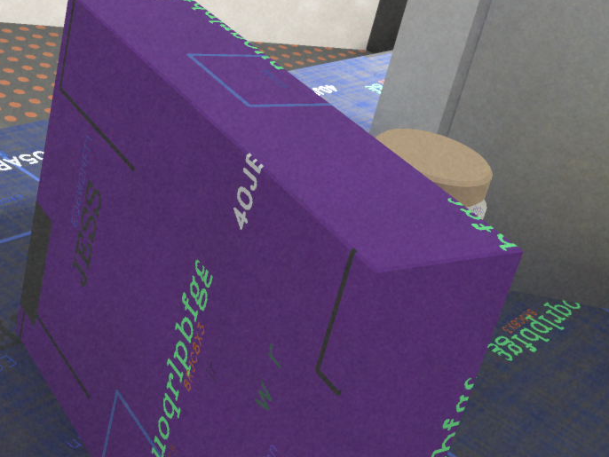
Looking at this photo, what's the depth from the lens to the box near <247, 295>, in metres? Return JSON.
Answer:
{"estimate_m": 0.332}
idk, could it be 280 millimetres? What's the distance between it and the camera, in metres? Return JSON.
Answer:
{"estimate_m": 0.332}
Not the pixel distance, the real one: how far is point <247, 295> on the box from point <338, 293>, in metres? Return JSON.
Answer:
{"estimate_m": 0.047}
